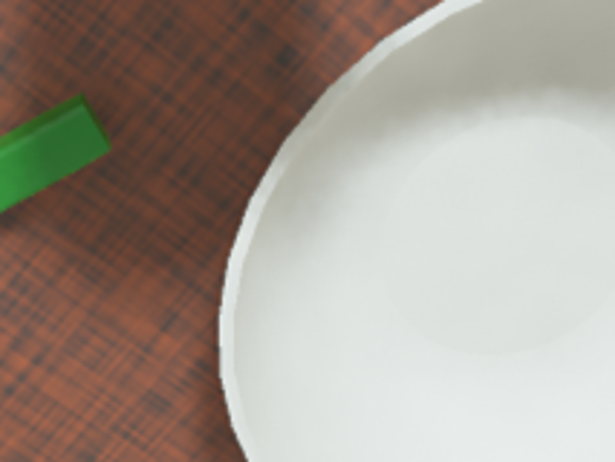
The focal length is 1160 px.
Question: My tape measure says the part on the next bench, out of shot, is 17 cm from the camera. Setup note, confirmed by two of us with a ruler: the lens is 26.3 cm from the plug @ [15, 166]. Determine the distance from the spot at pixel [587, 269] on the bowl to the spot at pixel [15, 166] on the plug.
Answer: 14.9 cm.

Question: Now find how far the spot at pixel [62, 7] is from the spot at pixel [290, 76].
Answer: 5.7 cm.

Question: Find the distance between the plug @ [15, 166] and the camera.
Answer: 26.3 cm.

